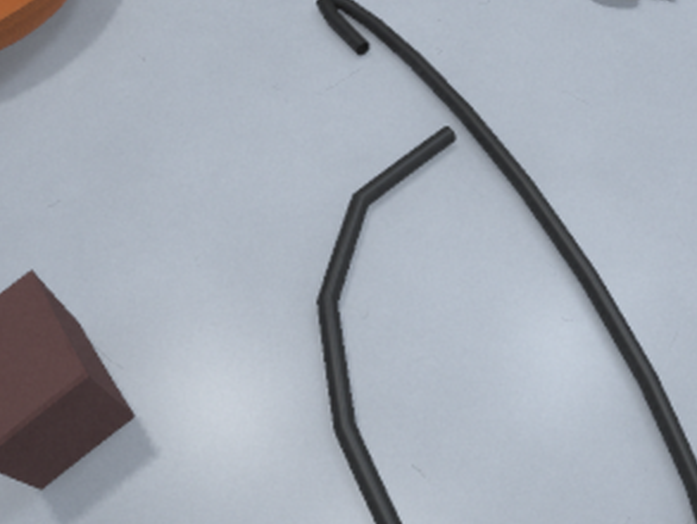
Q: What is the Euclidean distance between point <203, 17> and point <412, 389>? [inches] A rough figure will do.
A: 6 in
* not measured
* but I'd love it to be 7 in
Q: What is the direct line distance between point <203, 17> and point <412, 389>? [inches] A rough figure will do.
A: Close to 6 in.
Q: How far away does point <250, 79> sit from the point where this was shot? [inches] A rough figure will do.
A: 8 in.
